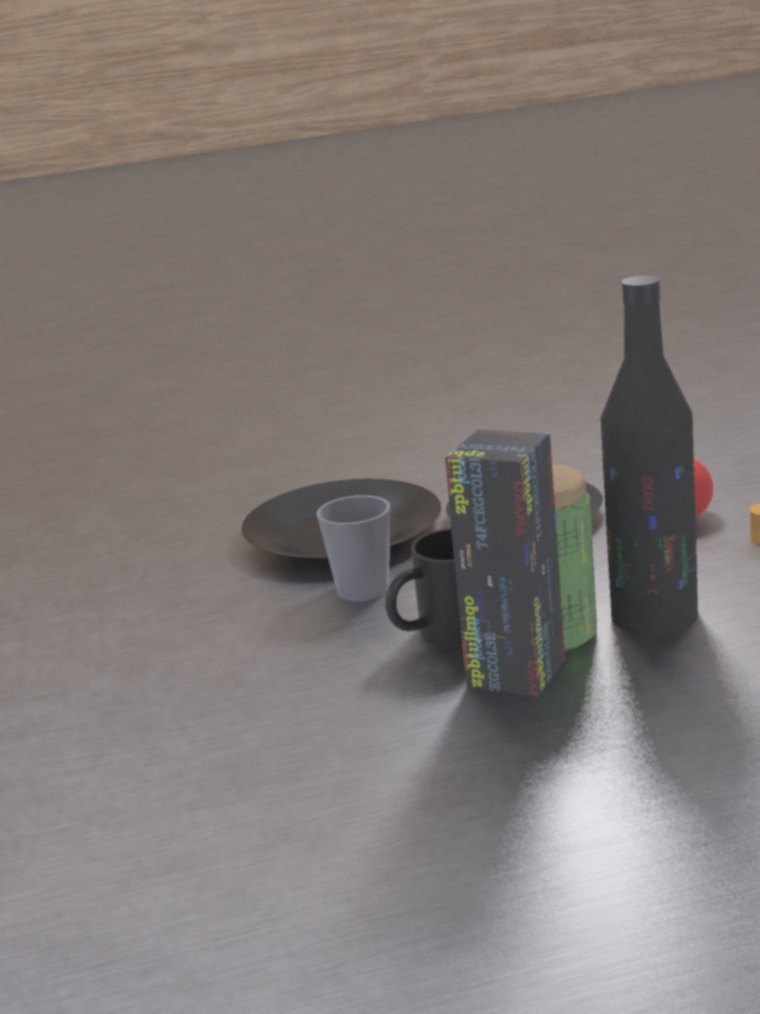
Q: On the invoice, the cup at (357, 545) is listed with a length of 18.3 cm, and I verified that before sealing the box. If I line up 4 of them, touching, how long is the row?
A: 73.2 cm.
